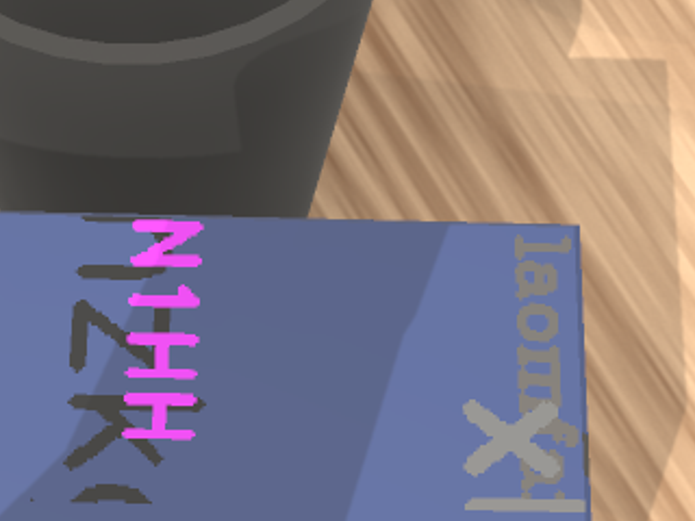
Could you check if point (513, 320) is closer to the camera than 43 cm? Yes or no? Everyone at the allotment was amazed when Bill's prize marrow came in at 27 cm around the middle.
yes
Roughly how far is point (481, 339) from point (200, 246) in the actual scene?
4 cm
